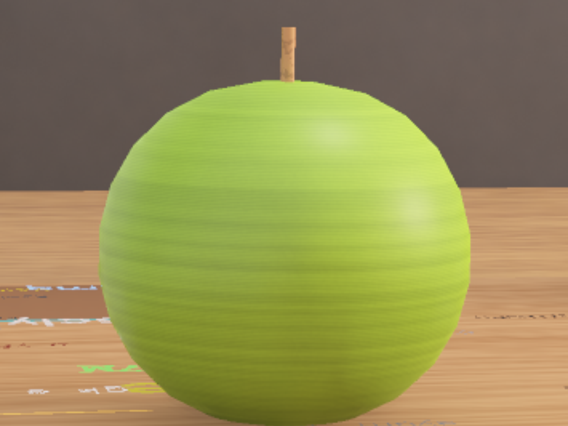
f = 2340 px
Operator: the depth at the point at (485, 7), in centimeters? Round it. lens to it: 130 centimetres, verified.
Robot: I'll go with the given 130 centimetres.
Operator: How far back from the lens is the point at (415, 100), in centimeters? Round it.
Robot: 129 centimetres from the camera.
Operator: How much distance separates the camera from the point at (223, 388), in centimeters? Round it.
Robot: The camera is 53 centimetres from the point at (223, 388).
